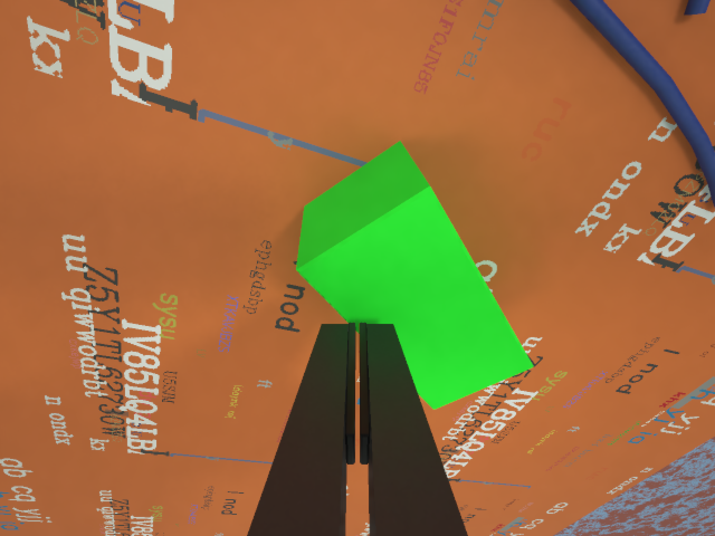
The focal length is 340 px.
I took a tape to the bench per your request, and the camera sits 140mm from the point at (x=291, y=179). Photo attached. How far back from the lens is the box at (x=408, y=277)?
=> 111mm
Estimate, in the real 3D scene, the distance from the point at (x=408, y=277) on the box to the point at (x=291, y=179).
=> 66mm
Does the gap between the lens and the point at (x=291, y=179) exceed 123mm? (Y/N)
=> Y
